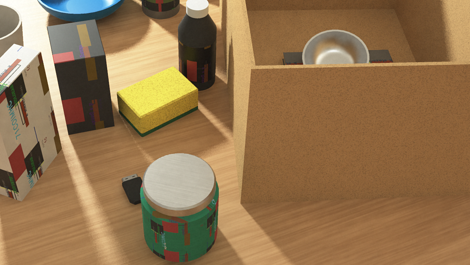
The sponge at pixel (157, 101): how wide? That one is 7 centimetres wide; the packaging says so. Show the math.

Physical size ~ 7.0 cm (given)
No estimate is needed, so the answer is 7.0 cm.
